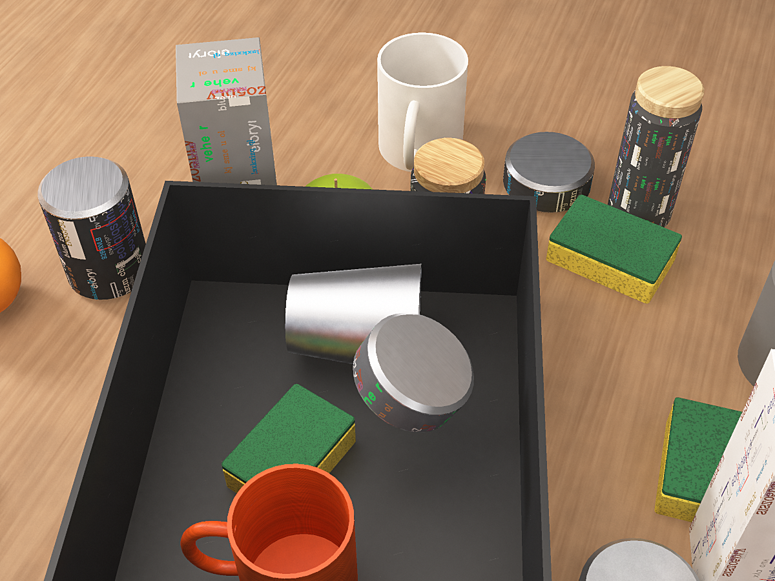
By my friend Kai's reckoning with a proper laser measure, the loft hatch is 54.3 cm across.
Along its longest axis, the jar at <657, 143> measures 13.8 cm.
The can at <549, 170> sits 96.2 cm from the camera.
